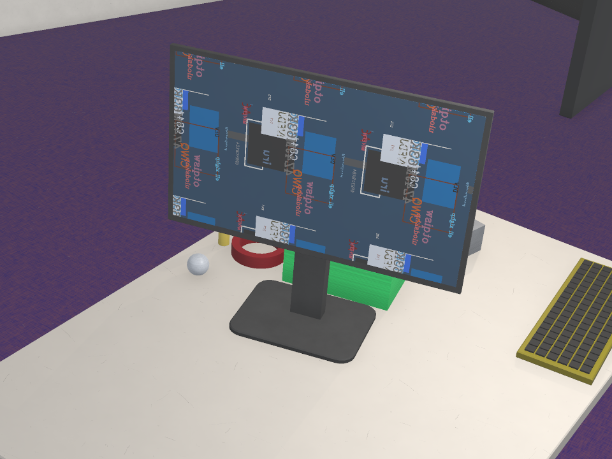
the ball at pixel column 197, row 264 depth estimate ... 1.9 metres.
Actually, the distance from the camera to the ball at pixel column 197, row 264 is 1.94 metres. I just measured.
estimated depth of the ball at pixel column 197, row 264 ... 1.94 metres.
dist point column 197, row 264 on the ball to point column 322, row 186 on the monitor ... 0.34 metres.
